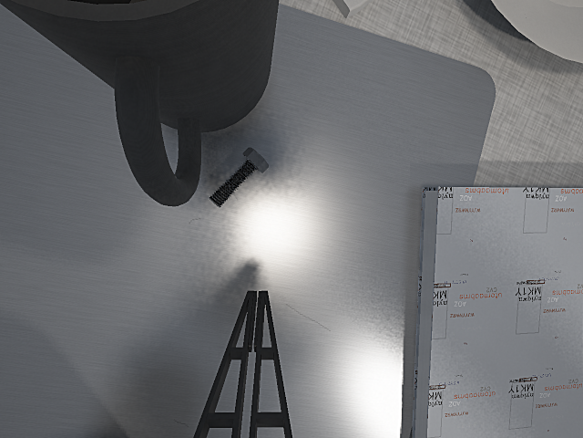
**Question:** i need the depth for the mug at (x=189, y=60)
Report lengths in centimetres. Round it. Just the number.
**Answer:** 8

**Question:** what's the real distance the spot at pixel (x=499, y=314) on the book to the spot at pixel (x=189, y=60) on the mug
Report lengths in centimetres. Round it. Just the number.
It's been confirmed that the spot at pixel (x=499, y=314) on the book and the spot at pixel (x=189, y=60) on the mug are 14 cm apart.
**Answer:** 14

